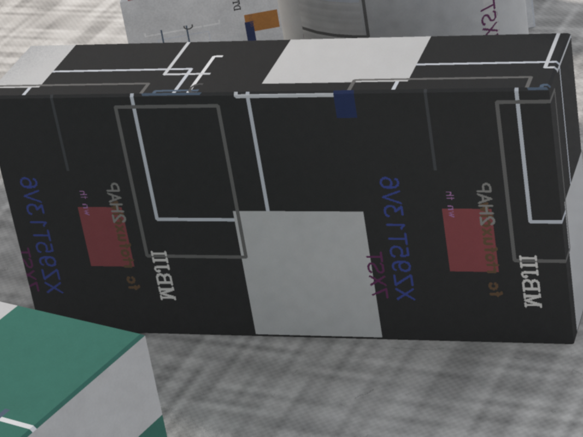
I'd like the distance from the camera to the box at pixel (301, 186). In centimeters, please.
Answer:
~61.3 centimetres
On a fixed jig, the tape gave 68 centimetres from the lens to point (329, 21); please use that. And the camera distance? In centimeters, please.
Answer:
68 centimetres
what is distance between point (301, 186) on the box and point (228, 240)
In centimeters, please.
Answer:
~3.4 centimetres
